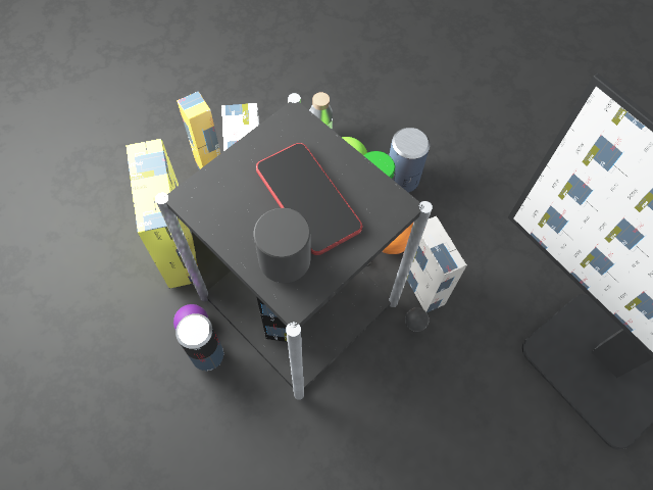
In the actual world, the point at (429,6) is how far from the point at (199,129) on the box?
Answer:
26.1 inches
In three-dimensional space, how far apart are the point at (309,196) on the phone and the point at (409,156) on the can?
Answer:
13.8 inches
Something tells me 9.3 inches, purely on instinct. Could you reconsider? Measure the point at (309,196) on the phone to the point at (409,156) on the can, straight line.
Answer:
13.8 inches
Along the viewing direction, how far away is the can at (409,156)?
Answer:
40.7 inches
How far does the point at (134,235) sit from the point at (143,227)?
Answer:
9.7 inches
